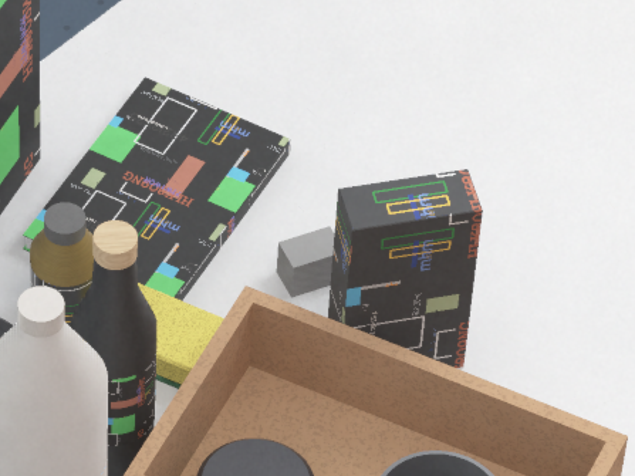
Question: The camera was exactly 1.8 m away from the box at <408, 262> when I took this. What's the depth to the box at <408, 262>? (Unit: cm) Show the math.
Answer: Depth = 180.0 cm (as stated)
Answer: 180.0 cm
